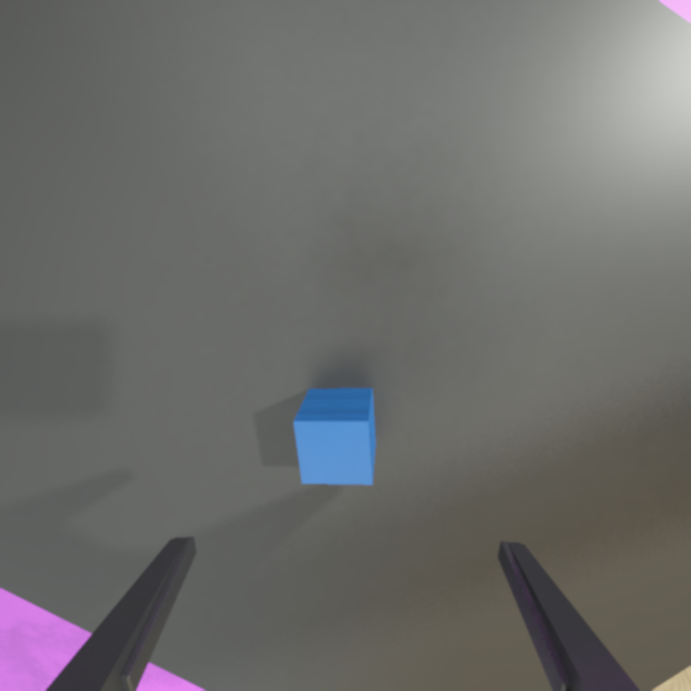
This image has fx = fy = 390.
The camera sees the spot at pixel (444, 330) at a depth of 17 centimetres.
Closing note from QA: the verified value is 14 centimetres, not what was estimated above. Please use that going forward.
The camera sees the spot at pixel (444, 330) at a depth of 14 centimetres.
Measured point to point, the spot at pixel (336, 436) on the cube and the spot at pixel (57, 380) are 13 centimetres apart.
